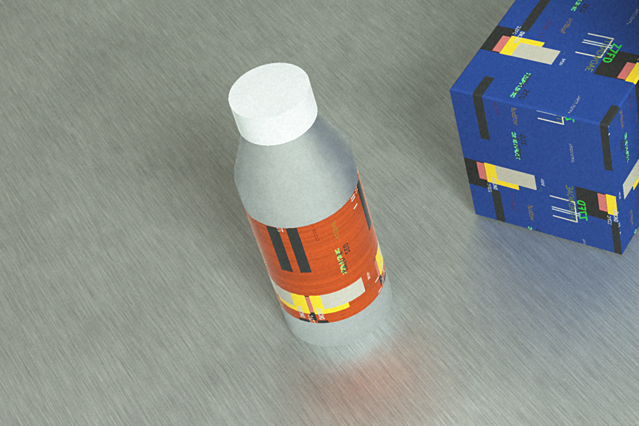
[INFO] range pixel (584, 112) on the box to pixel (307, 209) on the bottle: 0.112 m.
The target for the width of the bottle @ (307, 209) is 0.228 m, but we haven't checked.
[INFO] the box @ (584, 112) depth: 0.57 m.
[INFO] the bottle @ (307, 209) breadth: 0.045 m.
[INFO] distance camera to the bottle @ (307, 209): 0.557 m.
